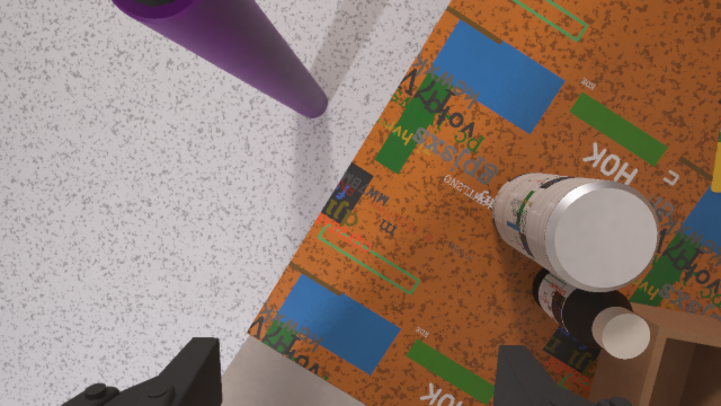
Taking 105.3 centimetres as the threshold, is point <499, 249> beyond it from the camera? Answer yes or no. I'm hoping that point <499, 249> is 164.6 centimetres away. no
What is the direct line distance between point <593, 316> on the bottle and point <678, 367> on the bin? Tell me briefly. Straight-line distance, point <593, 316> on the bottle to point <678, 367> on the bin: 16.4 centimetres.
